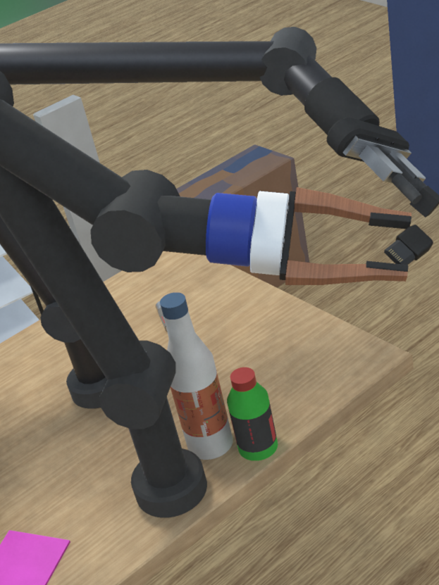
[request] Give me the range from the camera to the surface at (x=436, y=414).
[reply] 2294 mm
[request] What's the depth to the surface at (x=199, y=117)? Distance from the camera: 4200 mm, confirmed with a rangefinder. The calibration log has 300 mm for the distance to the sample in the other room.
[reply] 4200 mm
